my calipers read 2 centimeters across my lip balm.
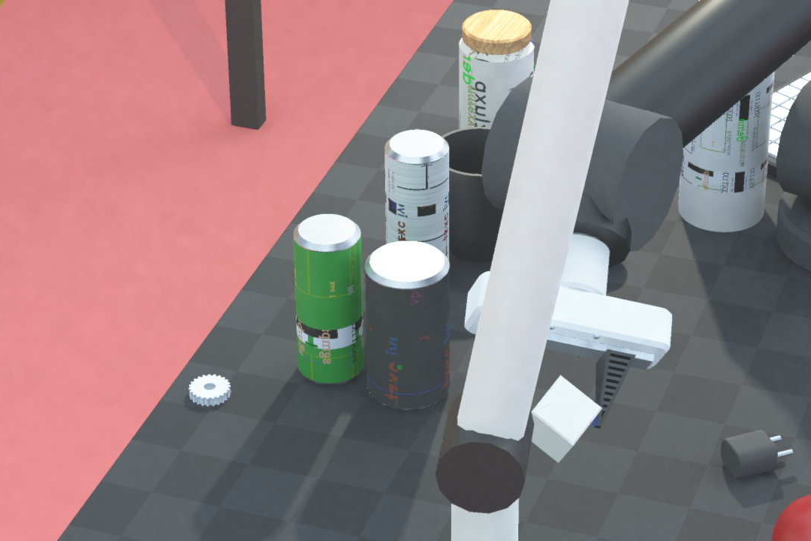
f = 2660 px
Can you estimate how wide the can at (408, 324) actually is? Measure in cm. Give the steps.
Depth ≈ 207.7 cm
Endpoints: (366, 325), (449, 325)
Size in pixels = 449 - 366 = 83 px
Real size = depth × size in pixels / focal length = 207.7 × 83 / 2660 = 6.5 cm
